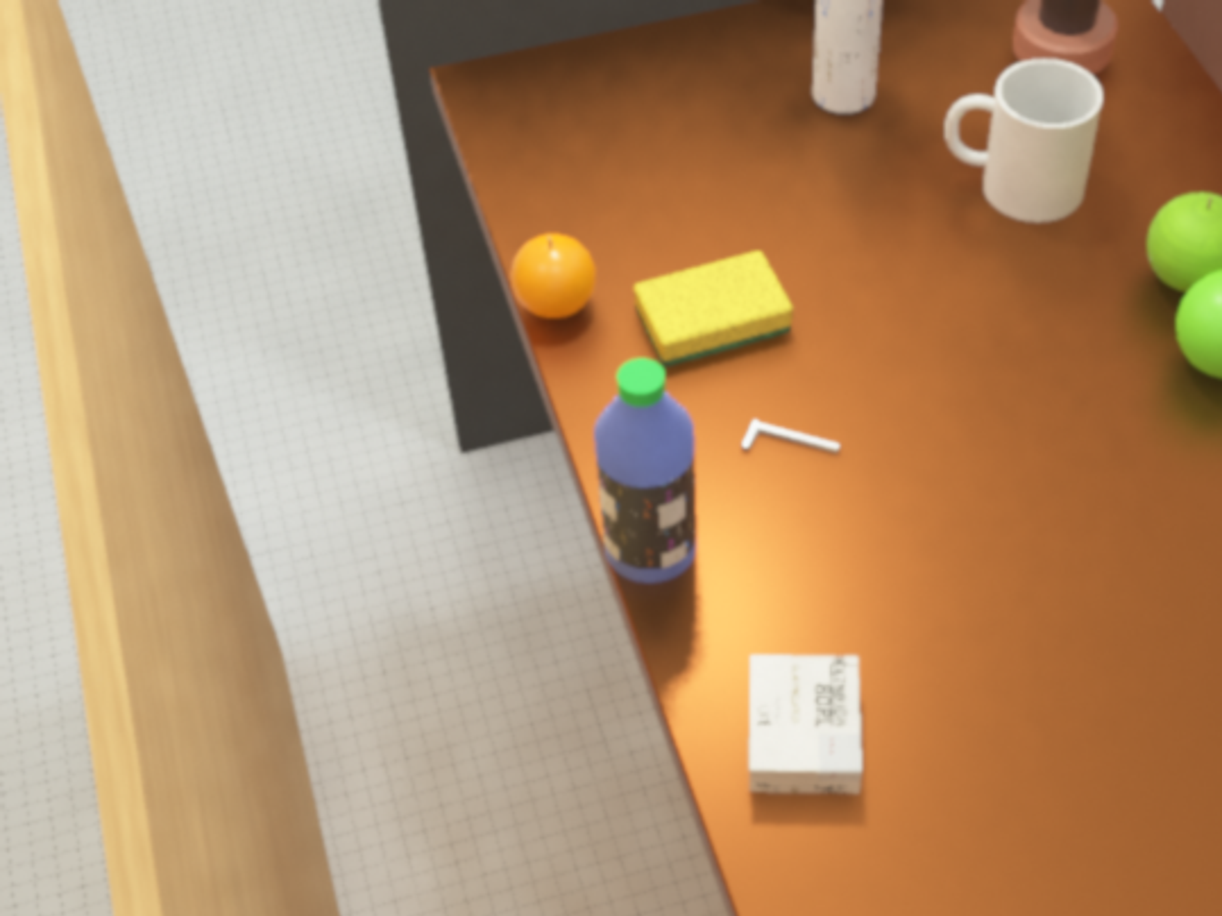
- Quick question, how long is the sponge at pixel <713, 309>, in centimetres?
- 10.9 centimetres
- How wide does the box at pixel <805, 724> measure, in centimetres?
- 6.8 centimetres
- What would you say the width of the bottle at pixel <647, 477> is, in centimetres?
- 6.2 centimetres
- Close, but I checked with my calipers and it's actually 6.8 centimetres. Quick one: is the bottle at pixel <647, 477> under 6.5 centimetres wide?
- no
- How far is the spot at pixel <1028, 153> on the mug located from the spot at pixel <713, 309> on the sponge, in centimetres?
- 30.8 centimetres
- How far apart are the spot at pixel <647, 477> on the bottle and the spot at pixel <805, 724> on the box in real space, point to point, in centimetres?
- 20.6 centimetres
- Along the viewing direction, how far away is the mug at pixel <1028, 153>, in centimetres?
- 159.5 centimetres
